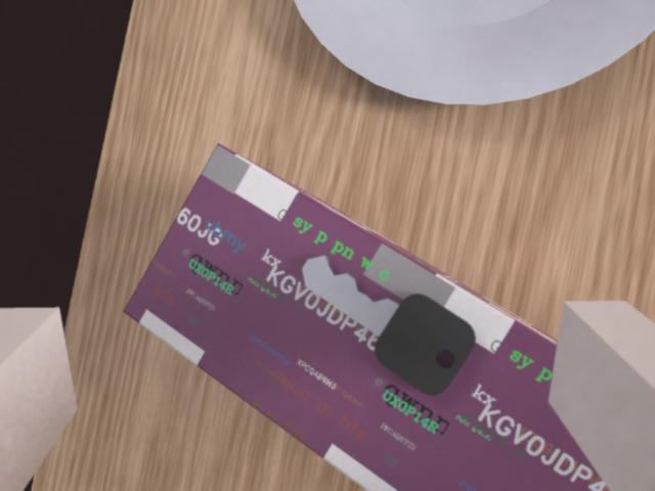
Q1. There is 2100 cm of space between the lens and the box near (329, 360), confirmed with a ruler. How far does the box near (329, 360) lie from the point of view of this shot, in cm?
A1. That 2100 cm doesn't fit this picture. I'd estimate 12.6 cm.

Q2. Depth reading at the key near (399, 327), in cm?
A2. ~12 cm.

